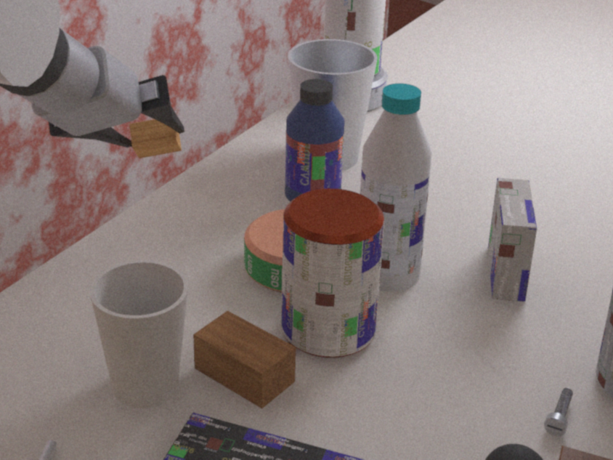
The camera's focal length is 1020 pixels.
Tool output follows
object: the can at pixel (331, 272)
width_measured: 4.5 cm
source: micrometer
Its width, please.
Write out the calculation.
Physical size ≈ 4.5 cm (as stated)
There's nothing to calculate: the width is 4.5 cm.
